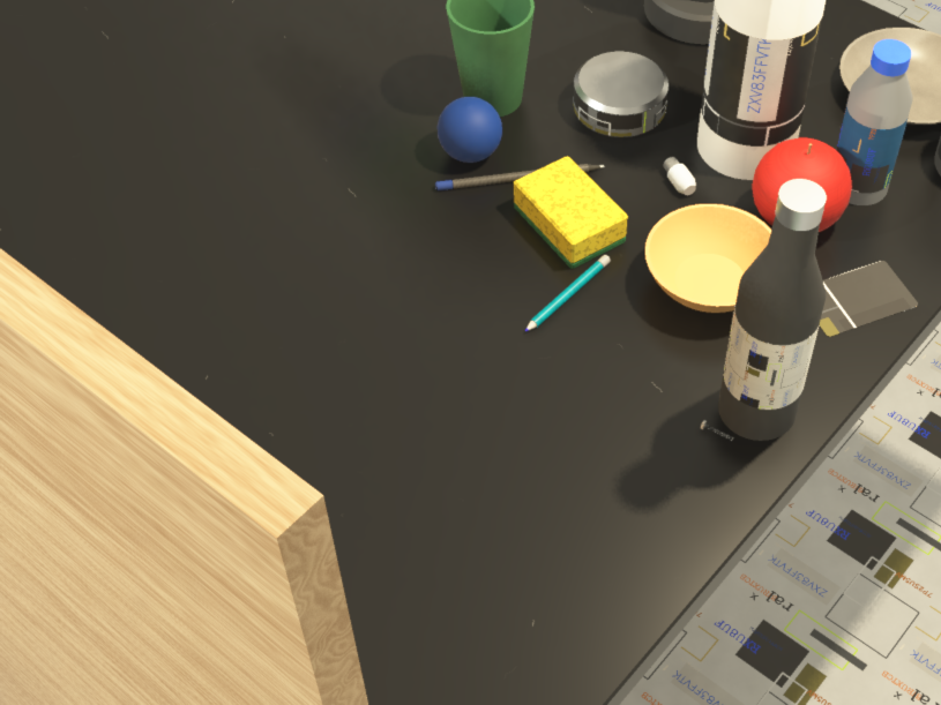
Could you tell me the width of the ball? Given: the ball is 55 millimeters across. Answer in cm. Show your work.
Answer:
Physical span ≈ 5.5 cm, as given
So the width is 5.5 cm.
